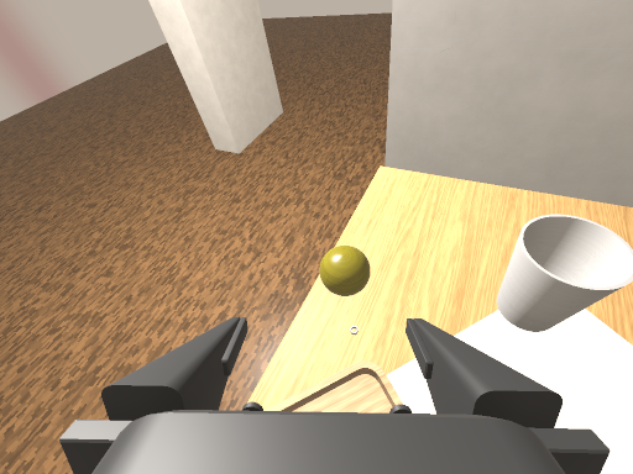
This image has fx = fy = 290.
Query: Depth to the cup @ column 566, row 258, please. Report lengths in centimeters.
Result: 31.2
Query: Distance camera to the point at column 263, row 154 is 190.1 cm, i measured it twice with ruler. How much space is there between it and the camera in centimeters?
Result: 190.1
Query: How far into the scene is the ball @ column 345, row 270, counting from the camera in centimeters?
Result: 34.9
